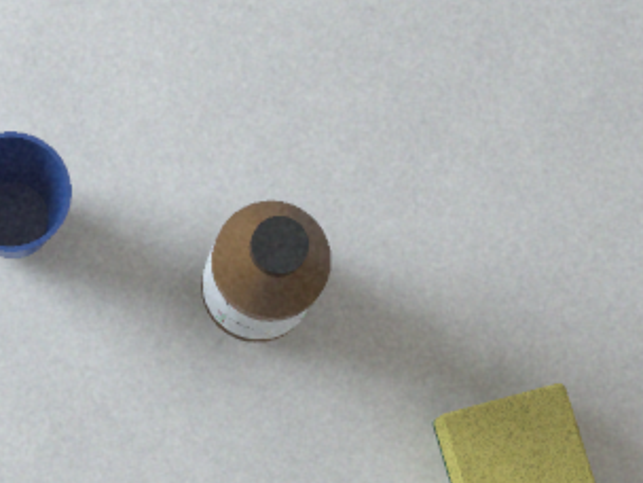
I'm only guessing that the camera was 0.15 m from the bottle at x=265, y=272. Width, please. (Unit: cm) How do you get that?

Distance: about 127.8 cm
Endpoints: (214, 246), (317, 298)
Span in pixels = sqrt((317 - 214)^2 + (298 - 246)^2) = 115 px
Focal length: about 2410 px
Physical span = distance * span in pixels / focal length = 127.8 * 115 / 2410 = 6.1 cm
